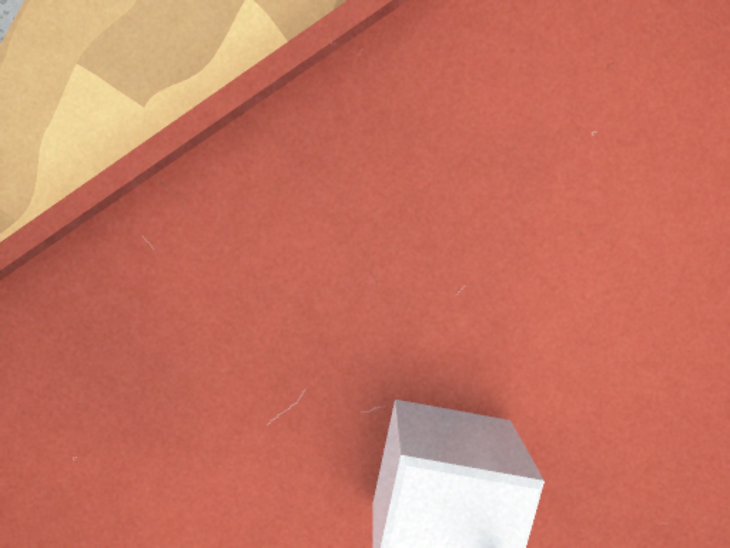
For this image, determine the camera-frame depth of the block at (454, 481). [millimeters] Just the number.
112
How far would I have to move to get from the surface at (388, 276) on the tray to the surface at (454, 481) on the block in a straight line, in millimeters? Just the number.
50
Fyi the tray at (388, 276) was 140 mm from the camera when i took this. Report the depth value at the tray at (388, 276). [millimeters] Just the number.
140
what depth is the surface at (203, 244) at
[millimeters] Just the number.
139
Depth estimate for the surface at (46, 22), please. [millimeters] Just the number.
132
